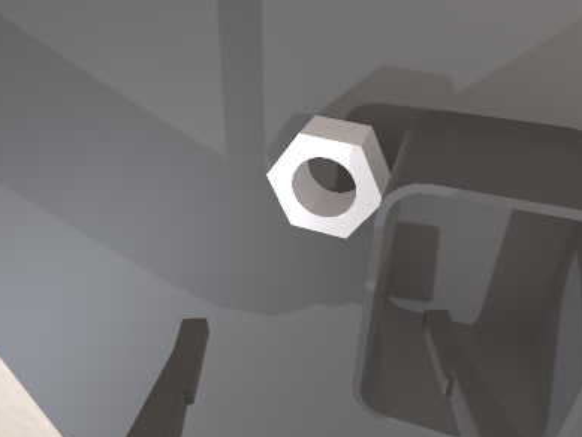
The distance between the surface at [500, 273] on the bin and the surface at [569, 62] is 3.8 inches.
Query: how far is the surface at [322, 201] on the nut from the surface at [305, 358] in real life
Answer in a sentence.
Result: The distance from the surface at [322, 201] on the nut to the surface at [305, 358] is 4.8 inches.
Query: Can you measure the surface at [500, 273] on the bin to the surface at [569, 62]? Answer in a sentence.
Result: Between the surface at [500, 273] on the bin and the surface at [569, 62], the distance is 3.8 inches.
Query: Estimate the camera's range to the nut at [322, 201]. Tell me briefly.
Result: The camera depth at the nut at [322, 201] is 8.7 inches.
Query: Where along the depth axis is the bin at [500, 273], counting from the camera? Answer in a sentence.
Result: The distance between the lens and the bin at [500, 273] is 8.6 inches.
